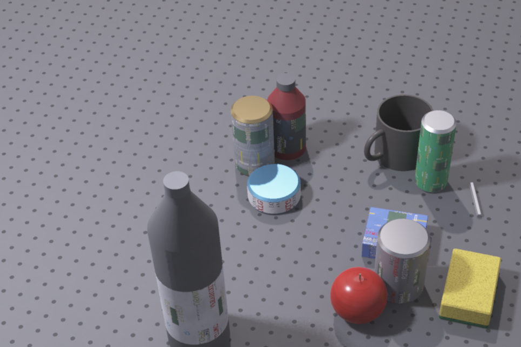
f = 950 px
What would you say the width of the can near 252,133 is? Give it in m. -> 0.06
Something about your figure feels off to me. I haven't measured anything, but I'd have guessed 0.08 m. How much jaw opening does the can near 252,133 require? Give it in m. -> 0.06
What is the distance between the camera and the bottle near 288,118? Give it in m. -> 1.51
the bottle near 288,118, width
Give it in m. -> 0.05
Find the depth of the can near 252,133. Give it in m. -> 1.48
